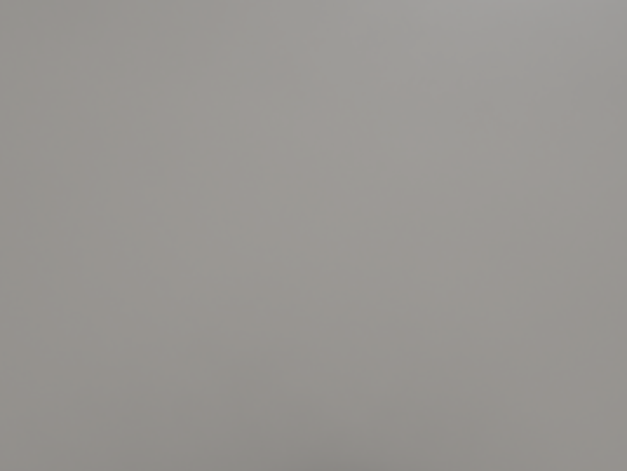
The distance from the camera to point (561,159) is 9cm.
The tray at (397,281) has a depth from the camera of 9.1cm.
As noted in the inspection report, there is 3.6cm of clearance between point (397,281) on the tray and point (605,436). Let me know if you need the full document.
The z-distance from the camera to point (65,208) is 9.2cm.
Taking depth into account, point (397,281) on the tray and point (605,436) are 3.6cm apart.
